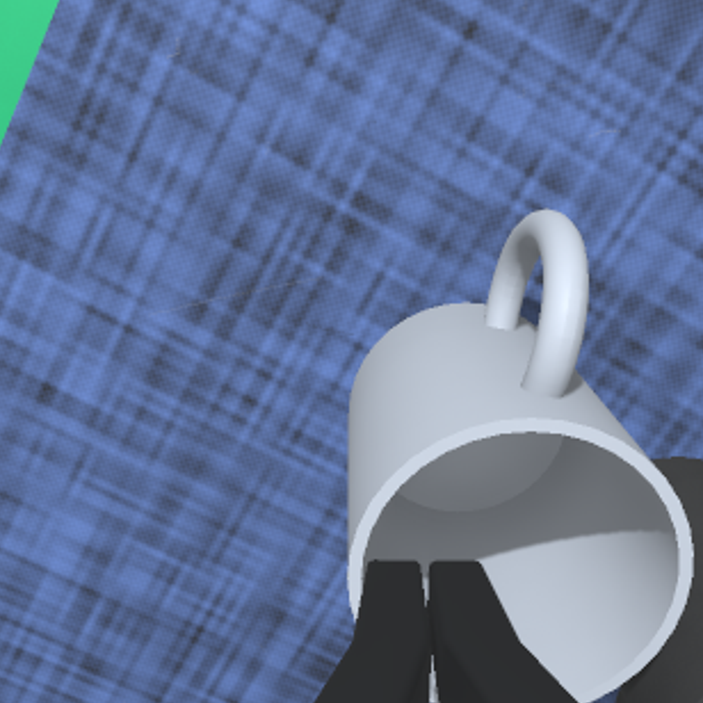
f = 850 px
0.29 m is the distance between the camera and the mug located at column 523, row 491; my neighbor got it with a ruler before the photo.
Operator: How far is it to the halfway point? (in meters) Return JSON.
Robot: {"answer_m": 0.145}
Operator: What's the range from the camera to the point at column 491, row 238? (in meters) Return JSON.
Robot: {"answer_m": 0.271}
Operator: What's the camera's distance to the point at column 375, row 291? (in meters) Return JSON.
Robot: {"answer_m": 0.275}
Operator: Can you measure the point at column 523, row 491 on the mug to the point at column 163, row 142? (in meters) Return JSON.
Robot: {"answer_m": 0.163}
